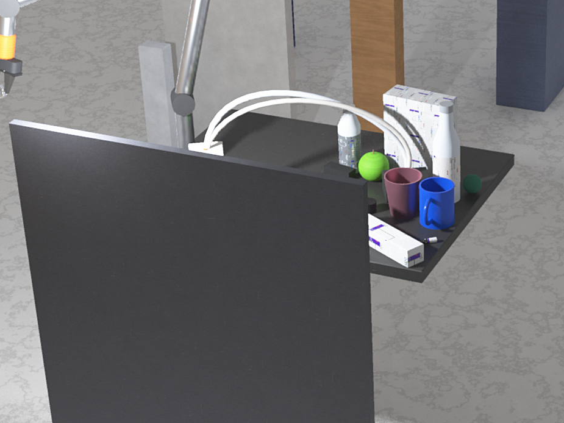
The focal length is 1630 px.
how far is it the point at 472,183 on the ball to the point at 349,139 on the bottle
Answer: Around 0.3 m
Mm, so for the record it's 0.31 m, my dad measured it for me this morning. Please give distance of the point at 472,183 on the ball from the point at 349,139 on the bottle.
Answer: 0.31 m
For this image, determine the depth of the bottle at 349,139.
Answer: Around 3.79 m
